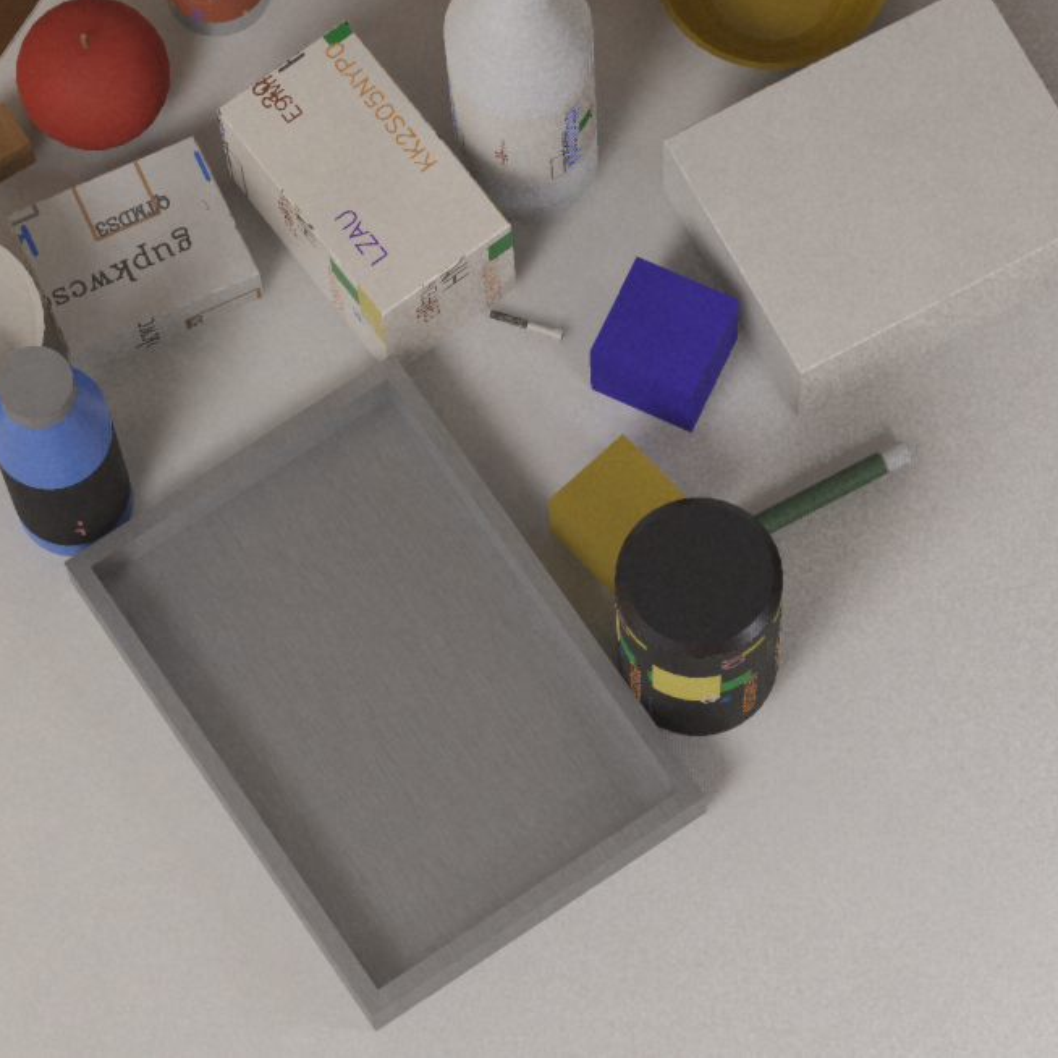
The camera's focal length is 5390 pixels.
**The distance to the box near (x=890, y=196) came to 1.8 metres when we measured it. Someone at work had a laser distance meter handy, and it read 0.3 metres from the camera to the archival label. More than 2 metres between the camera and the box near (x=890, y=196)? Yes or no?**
No

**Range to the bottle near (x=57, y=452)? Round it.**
1.7 metres

